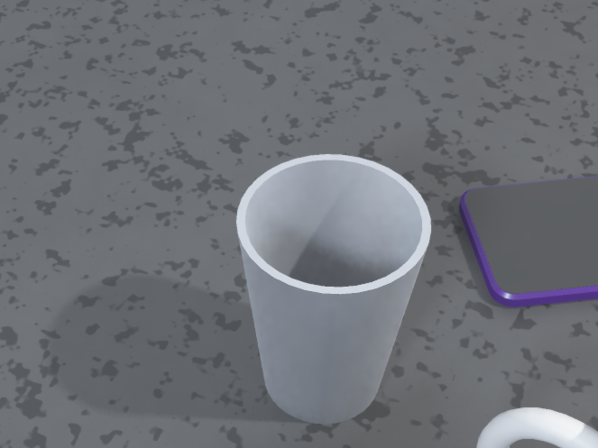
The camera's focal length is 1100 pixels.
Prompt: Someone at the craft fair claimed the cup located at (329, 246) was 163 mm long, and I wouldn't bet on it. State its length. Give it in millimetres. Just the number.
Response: 102

